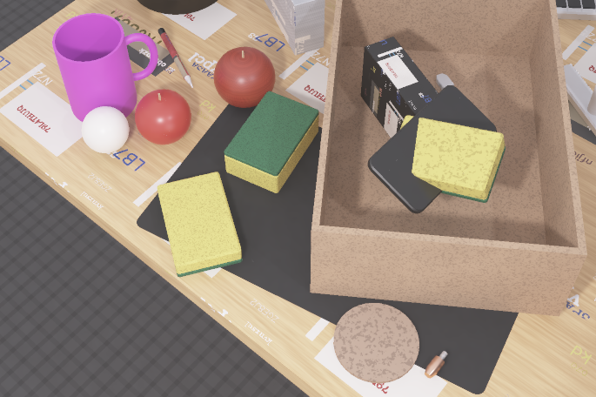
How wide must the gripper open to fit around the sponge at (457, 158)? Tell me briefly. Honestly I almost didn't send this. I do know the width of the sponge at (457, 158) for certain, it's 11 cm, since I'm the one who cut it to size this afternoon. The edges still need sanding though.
The true width of the sponge at (457, 158) is 11 cm.
